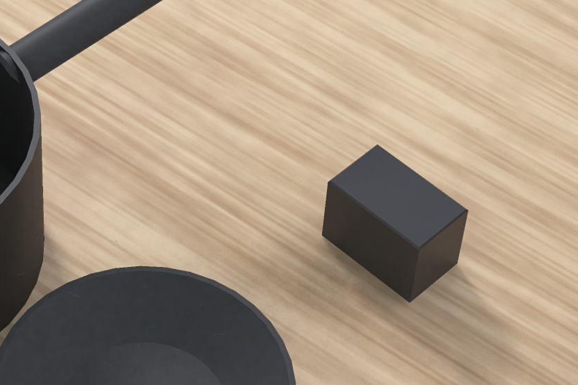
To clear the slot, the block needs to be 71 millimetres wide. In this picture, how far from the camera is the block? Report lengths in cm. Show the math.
Actual span ≈ 7.7 cm
Edges: (334, 176), (452, 266)
Apparent span = √((452 − 334)² + (266 − 176)²) = 148 px
Focal length ≈ 1870 px
Depth = focal length × actual span / apparent span = 1870 × 7.7 / 148 = 97.3 cm
